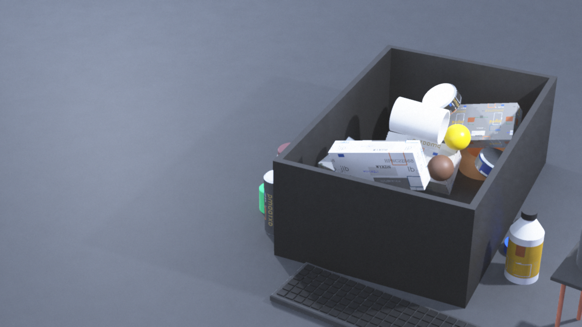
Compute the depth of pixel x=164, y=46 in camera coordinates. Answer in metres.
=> Pixel x=164, y=46 is at a depth of 3.02 metres.
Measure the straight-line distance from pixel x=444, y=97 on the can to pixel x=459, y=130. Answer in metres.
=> Taking depth into account, pixel x=444, y=97 on the can and pixel x=459, y=130 are 0.12 metres apart.
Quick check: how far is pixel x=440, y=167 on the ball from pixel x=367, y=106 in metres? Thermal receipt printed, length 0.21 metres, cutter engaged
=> Taking depth into account, pixel x=440, y=167 on the ball and pixel x=367, y=106 are 0.27 metres apart.
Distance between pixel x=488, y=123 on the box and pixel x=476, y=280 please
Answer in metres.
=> The vector from pixel x=488, y=123 on the box to pixel x=476, y=280 has a length of 0.43 metres.
